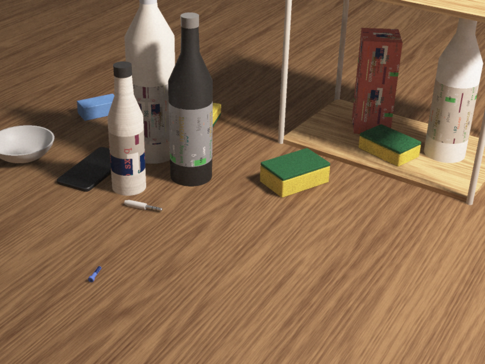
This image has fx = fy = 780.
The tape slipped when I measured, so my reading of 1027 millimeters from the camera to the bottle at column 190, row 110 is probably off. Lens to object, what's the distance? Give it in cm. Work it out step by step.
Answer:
True span ~ 7.4 cm
Endpoints: (168, 99), (212, 99)
Span in pixels = 212 - 168 = 44 px
Distance = focal length * true span / span in pixels = 780 * 7.4 / 44 = 131.2 cm
